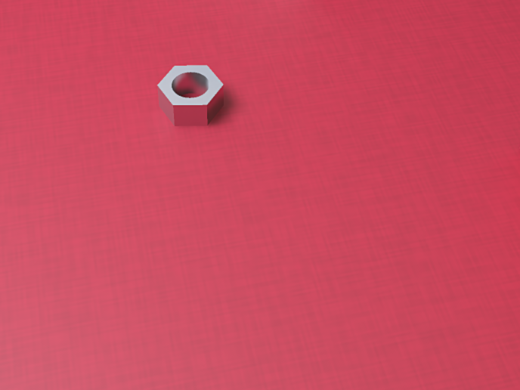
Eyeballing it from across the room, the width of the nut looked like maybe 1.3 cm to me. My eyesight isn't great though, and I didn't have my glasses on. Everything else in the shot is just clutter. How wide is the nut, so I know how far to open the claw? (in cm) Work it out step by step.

Distance from the camera ≈ 43.6 cm
Endpoints: (158, 96), (223, 95)
Apparent size = √((223 − 158)² + (96 − 95)²) = 65 px
Focal length ≈ 970 px
Actual size = distance from the camera × apparent size ÷ focal length = 43.6 × 65 ÷ 970 = 2.9 cm
